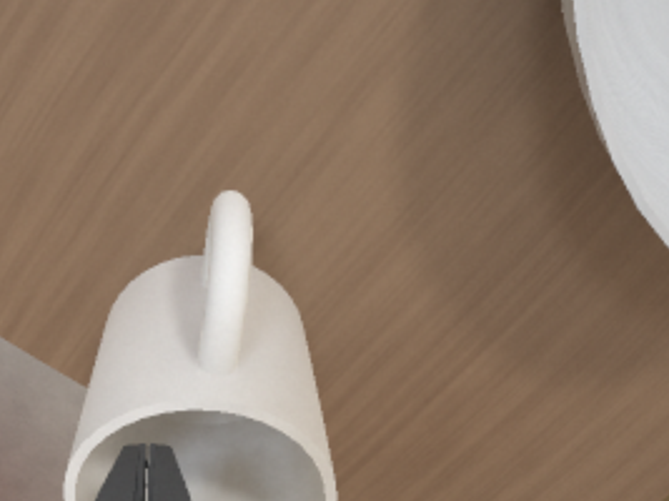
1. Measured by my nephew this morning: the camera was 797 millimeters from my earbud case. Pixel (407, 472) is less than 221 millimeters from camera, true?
Nope
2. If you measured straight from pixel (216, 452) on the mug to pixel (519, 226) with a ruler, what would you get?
135 millimeters
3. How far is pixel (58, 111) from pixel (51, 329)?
80 millimeters
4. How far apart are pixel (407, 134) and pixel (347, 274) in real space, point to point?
53 millimeters
